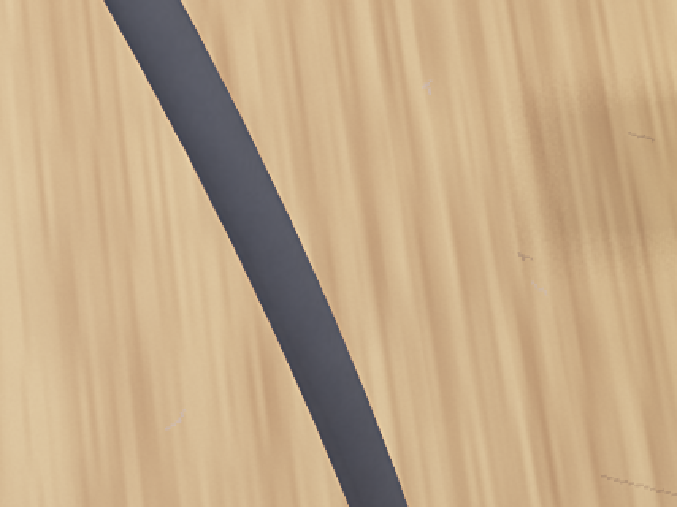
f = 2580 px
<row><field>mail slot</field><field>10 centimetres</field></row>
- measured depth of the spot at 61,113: 62 centimetres
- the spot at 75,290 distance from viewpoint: 60 centimetres
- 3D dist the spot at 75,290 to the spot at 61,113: 5 centimetres
